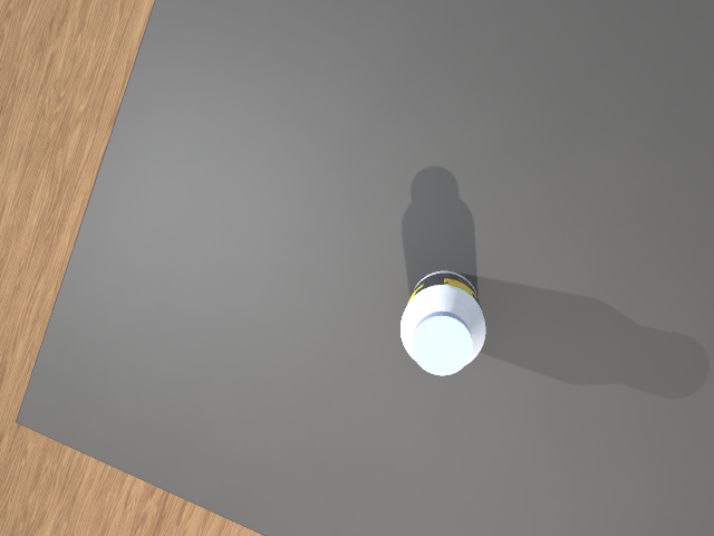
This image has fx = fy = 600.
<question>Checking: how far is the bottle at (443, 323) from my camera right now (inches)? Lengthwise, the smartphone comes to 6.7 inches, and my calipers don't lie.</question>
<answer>Around 11.5 inches.</answer>
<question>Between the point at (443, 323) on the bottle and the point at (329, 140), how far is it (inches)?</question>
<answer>Around 7.3 inches.</answer>
